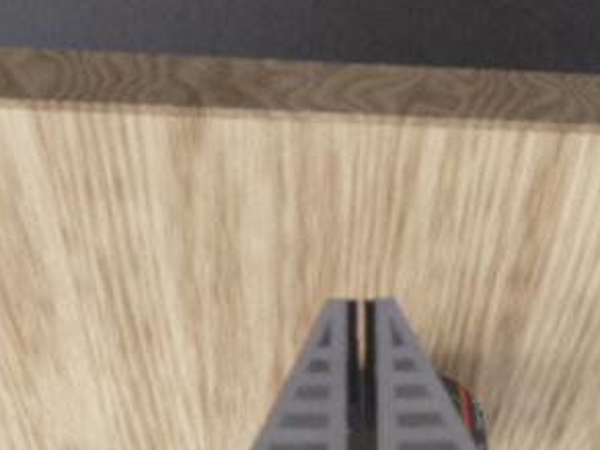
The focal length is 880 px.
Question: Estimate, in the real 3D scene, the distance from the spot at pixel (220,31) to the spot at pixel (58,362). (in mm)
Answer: 650

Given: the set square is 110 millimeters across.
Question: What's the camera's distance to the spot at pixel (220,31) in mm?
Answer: 914

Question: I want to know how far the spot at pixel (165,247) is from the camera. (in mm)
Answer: 274

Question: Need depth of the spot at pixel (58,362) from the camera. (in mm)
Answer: 313

